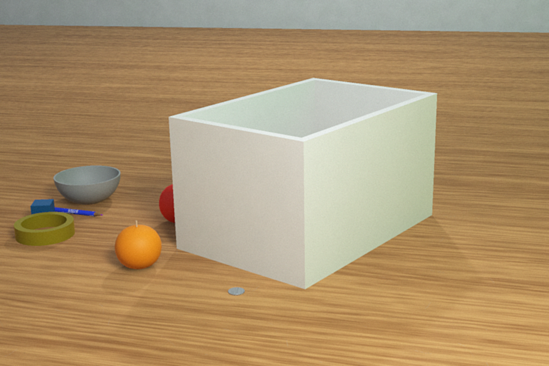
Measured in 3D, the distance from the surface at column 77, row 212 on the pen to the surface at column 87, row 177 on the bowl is 0.14 metres.
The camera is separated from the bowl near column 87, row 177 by 1.62 metres.
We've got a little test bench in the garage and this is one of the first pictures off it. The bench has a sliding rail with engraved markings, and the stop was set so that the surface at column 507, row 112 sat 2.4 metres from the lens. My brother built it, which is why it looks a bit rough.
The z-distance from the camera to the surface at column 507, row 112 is 2.4 metres.
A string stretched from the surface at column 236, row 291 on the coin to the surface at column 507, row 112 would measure 1.39 metres.
